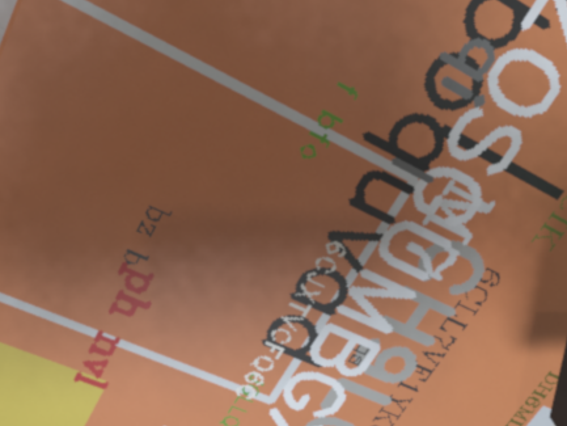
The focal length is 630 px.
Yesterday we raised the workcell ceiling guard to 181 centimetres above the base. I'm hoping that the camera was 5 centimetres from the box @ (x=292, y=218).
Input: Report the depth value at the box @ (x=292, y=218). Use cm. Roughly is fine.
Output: 10
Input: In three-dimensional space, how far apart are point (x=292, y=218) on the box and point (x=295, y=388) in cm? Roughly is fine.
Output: 3
